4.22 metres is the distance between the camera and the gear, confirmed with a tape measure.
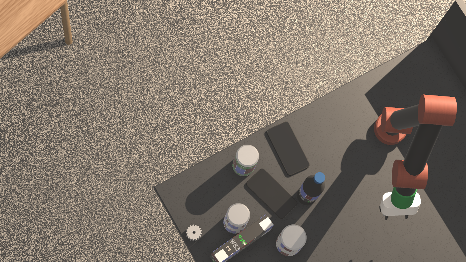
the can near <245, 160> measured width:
0.08 metres
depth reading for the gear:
4.22 metres
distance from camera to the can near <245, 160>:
4.18 metres
